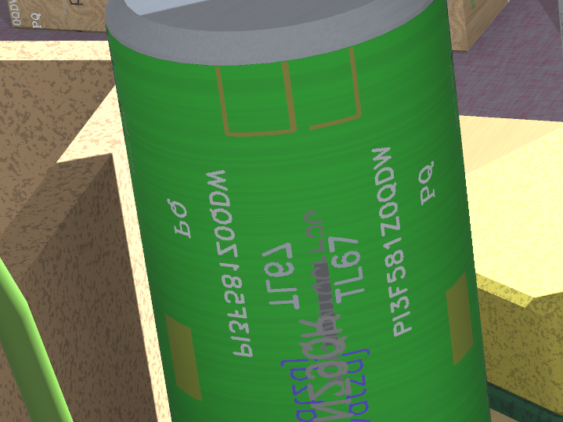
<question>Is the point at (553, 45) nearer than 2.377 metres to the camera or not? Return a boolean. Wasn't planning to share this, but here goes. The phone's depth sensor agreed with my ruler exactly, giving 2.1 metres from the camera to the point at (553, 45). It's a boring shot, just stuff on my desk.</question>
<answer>true</answer>
